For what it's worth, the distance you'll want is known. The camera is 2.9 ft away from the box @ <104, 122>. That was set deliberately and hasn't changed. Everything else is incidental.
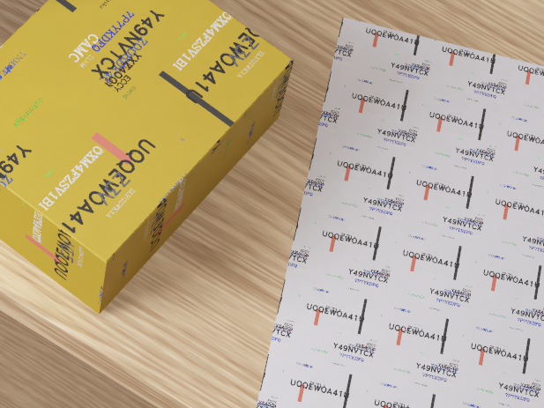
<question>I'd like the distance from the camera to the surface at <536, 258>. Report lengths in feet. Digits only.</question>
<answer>3.1</answer>
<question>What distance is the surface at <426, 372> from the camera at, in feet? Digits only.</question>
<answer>3</answer>
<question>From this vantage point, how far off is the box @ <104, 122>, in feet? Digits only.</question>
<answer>2.9</answer>
